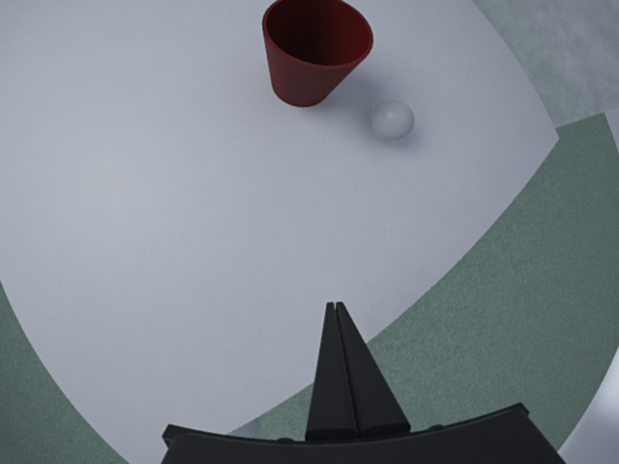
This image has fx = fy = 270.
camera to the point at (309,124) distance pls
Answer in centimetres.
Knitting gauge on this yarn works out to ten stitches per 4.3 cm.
Roughly 24.1 cm from the viewpoint.
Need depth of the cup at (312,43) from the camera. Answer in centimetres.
21.3 cm from the camera.
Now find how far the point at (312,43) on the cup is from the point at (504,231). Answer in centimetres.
Around 155.2 cm, point to point.
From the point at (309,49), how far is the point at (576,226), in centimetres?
Close to 259.6 cm.
